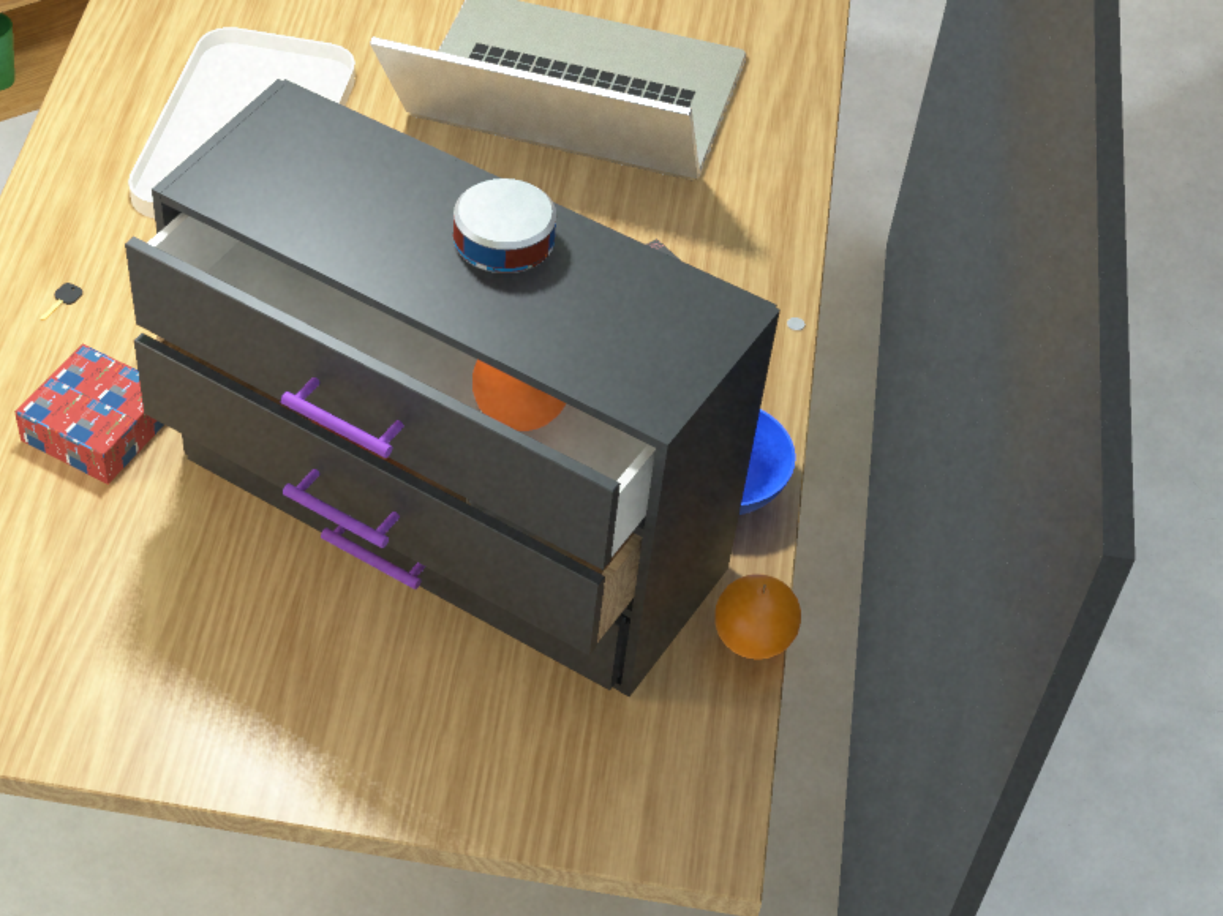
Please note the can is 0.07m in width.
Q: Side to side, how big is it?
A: 0.07m
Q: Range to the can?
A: 1.44m
